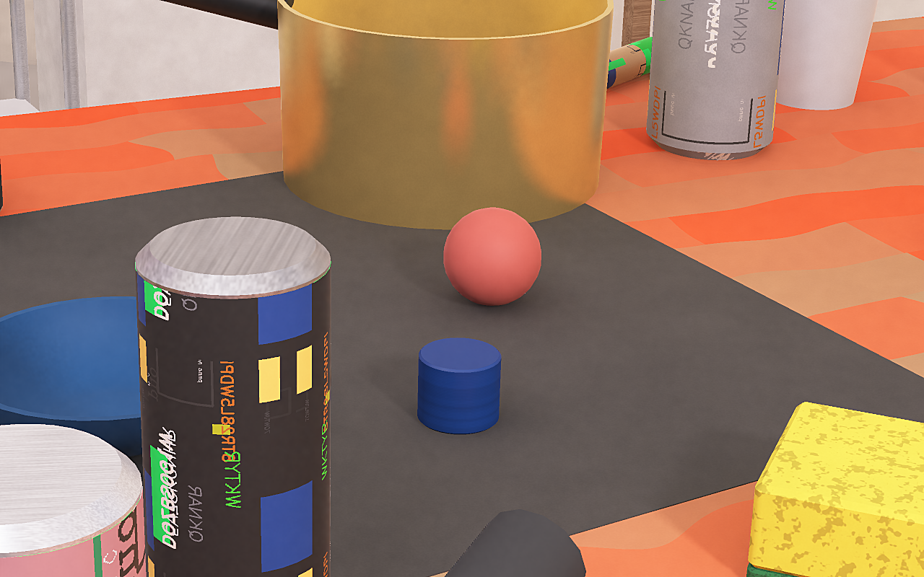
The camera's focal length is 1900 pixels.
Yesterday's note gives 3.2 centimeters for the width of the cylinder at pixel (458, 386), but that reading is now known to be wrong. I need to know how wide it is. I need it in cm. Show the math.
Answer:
Depth ≈ 71.3 cm
Opposite edges: (418, 385), (500, 387)
Apparent span = √((500 − 418)² + (387 − 385)²) = 82 px
Real span = depth × apparent span ÷ focal length = 71.3 × 82 ÷ 1900 = 3.1 cm
